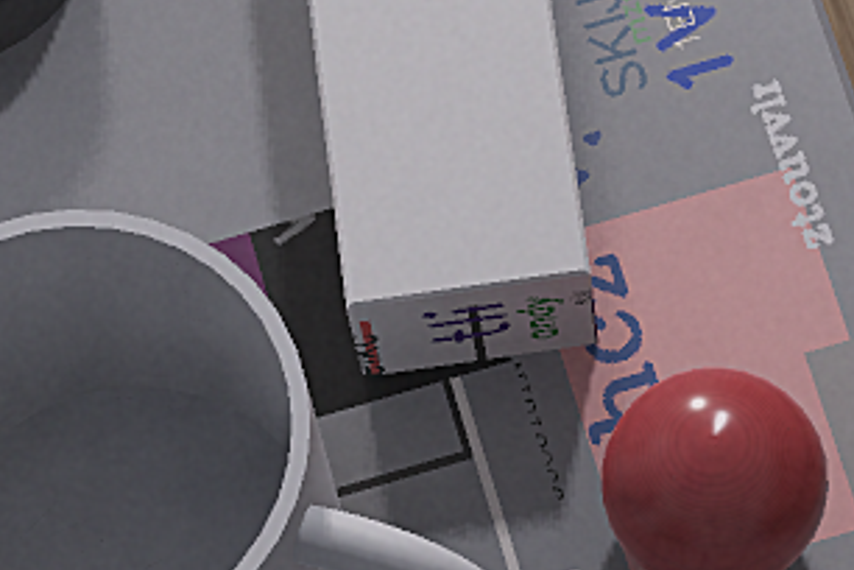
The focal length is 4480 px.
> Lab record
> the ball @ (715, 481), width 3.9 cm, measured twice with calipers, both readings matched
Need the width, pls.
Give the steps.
Physical span ≈ 3.9 cm (given)
Answer: 3.9 cm
